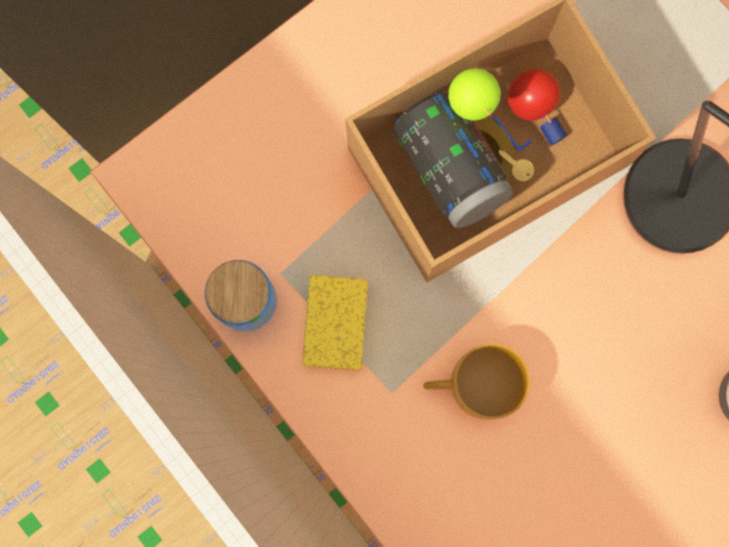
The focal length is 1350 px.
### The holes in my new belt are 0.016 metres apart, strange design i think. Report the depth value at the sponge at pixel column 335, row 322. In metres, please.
1.67 metres from the camera.

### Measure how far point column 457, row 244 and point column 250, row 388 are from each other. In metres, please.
roughly 0.86 metres

